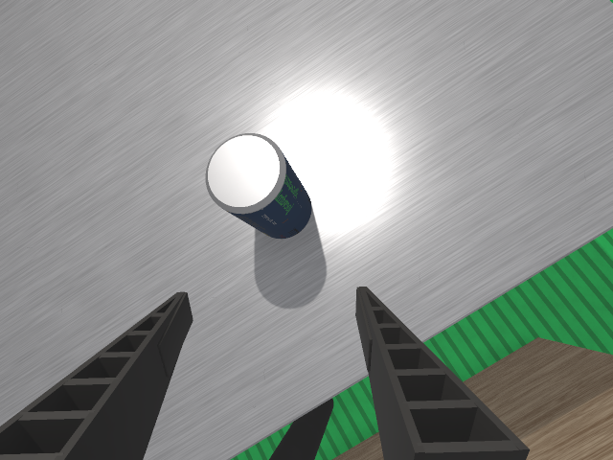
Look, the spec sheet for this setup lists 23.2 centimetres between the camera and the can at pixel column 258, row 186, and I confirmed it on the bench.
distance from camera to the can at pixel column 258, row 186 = 23.2 centimetres
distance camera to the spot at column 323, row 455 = 105.8 centimetres
